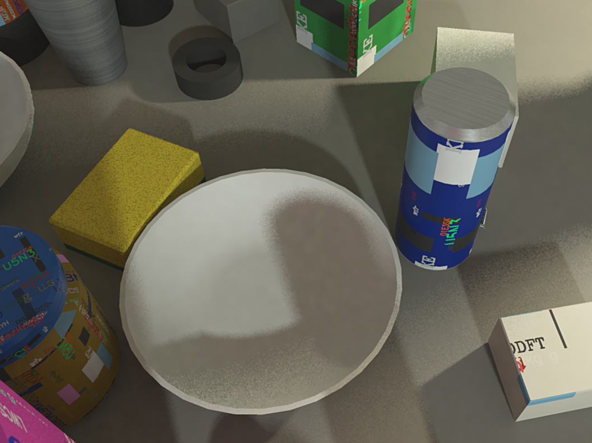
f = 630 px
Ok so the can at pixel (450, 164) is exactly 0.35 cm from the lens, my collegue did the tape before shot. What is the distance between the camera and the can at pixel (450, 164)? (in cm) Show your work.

0.35 cm can't be right, so I'll go by the picture.
True size ≈ 5.1 cm
Endpoints: (405, 154), (493, 182)
Apparent size = √((493 - 405)² + (182 - 154)²) = 92 px
Distance = focal length × true size / apparent size = 630 × 5.1 / 92 = 34.9 cm
